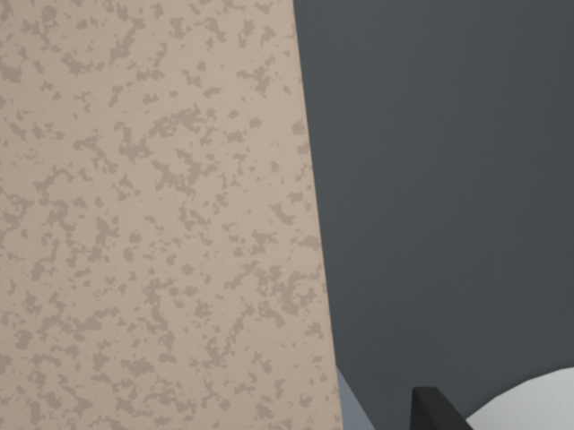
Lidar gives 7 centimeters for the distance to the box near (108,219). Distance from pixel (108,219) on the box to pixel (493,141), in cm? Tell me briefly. 10 centimeters
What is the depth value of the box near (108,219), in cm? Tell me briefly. 7 centimeters.
